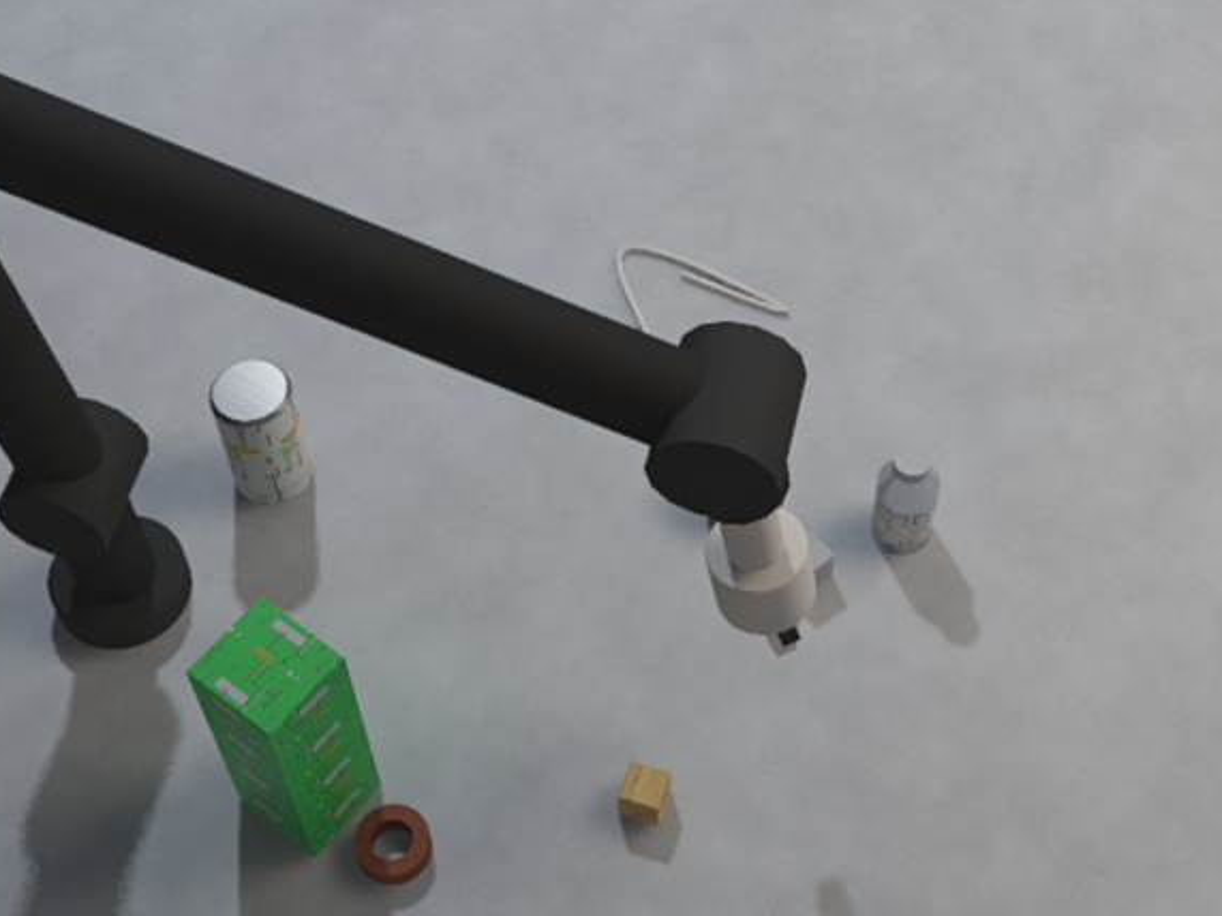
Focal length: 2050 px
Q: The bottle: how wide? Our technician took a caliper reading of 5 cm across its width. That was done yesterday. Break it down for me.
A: Real size ≈ 5.0 cm, as given
No estimate is needed, so the answer is 5.0 cm.
